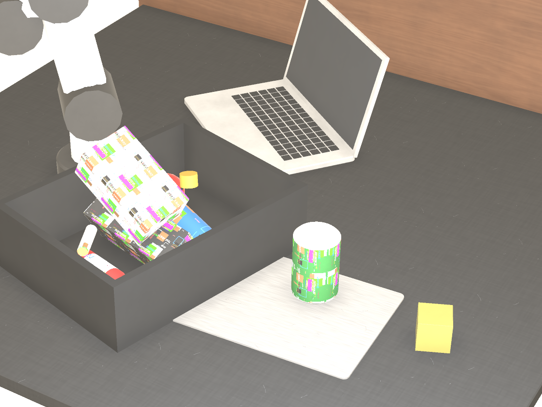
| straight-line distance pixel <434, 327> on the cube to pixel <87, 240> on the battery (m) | 0.6 |
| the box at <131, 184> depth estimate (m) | 2 |
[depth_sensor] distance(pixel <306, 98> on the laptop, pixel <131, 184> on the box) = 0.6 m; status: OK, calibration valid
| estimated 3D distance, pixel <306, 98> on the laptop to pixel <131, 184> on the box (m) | 0.6 |
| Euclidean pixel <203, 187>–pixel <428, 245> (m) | 0.4 |
